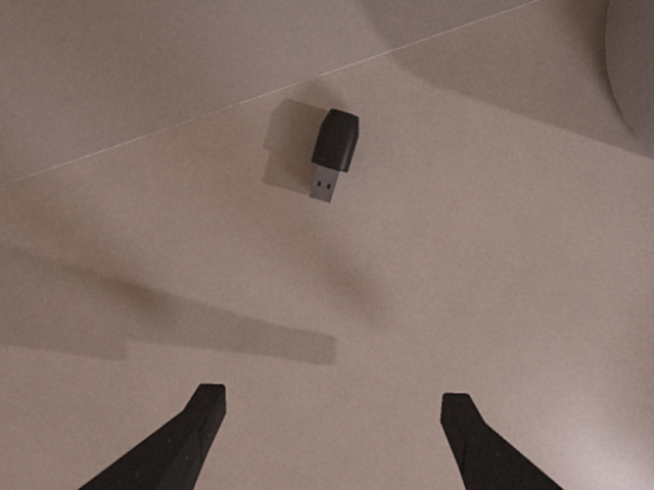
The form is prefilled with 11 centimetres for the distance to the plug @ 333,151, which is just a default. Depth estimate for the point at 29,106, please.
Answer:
14 centimetres
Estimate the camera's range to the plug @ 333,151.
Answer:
13 centimetres
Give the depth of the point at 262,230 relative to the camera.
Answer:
15 centimetres
